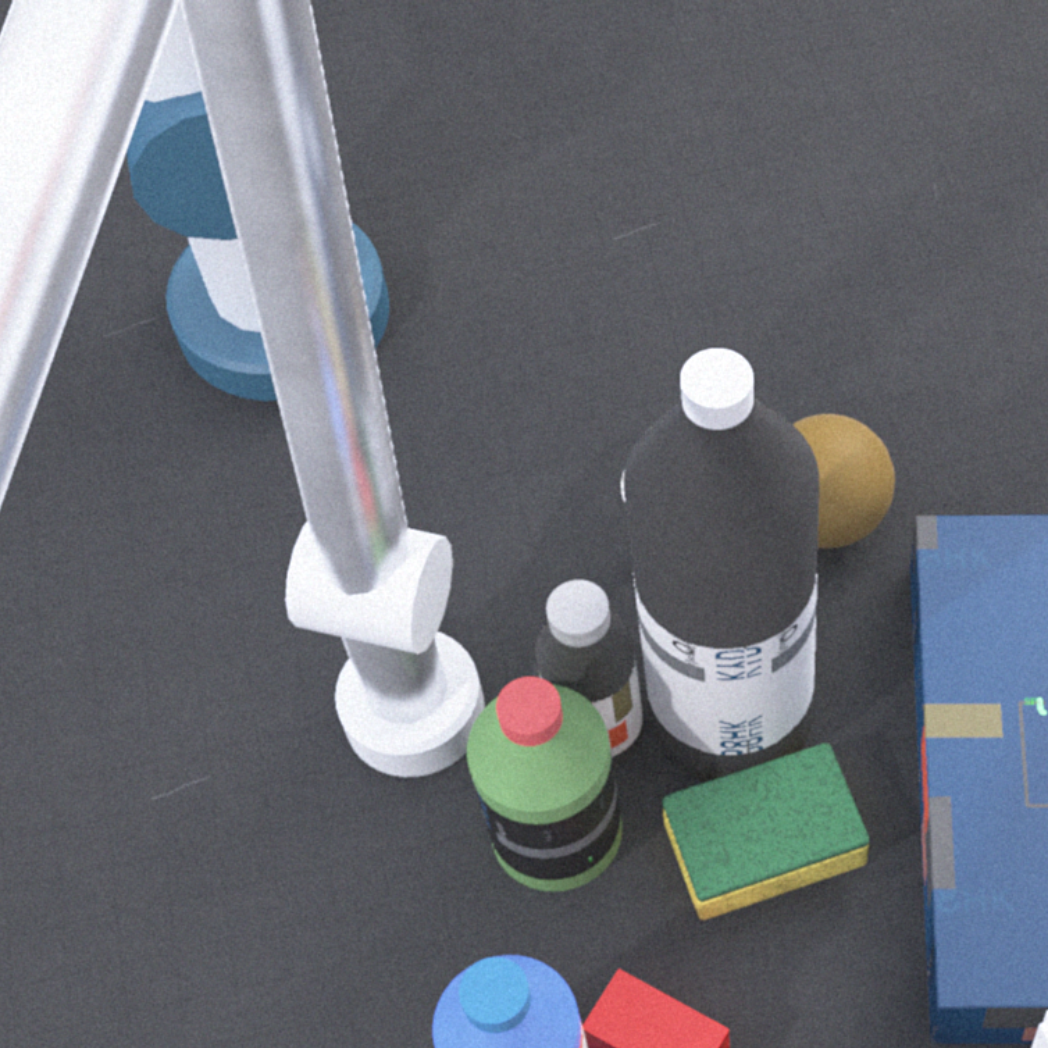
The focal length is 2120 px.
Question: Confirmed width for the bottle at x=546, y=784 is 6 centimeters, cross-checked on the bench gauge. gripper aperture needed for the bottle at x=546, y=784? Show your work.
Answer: Real size = 6.0 cm (your figure)
So the width is 6.0 cm.
